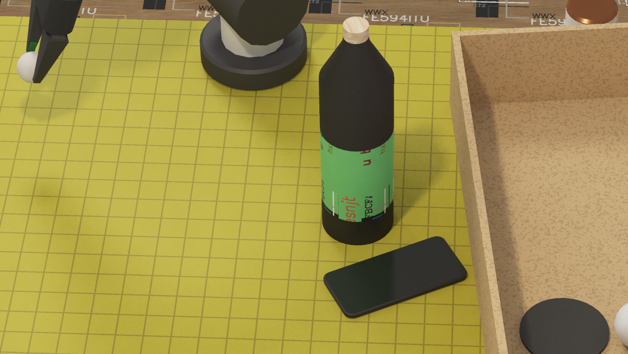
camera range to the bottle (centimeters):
283
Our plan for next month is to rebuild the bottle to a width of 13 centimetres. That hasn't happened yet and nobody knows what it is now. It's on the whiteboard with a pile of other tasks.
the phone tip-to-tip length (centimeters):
16
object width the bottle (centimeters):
9
